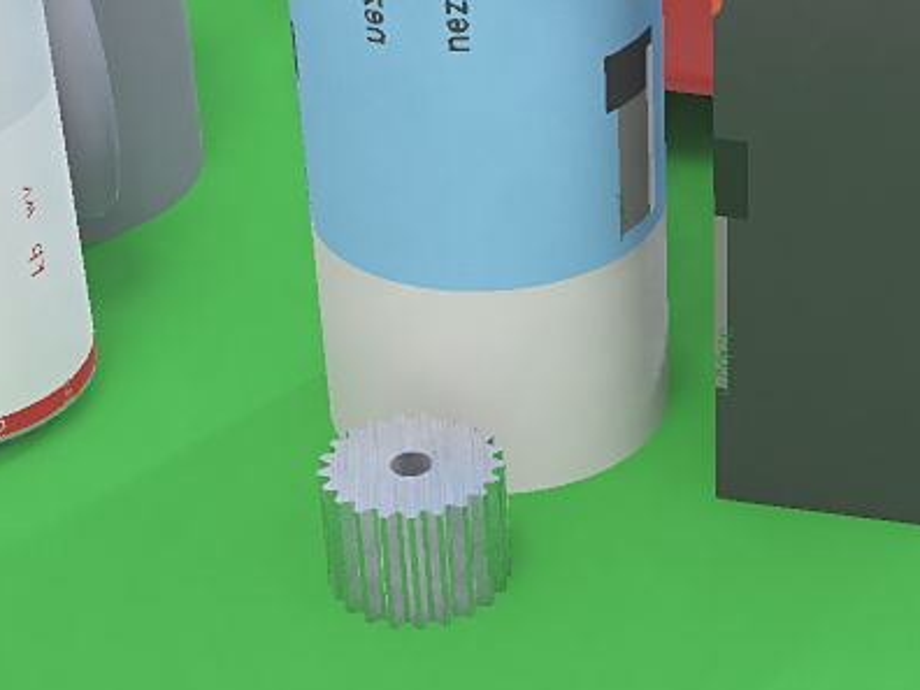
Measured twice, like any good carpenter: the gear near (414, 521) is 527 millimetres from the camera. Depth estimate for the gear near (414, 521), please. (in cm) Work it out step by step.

Distance from the camera ≈ 52.7 cm (given)
There's nothing to calculate: the depth is 52.7 cm.
